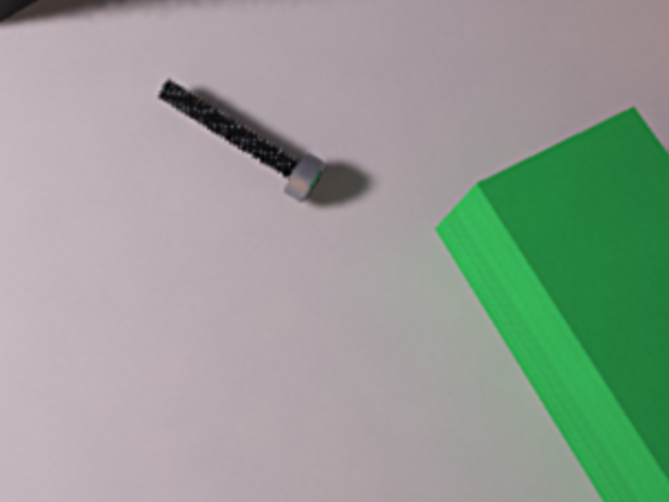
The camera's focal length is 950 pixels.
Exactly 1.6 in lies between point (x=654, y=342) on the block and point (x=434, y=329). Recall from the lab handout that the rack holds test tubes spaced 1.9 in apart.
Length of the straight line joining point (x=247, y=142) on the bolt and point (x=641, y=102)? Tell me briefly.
3.6 in
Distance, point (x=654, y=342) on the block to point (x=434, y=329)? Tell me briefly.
You said it's 1.6 in.
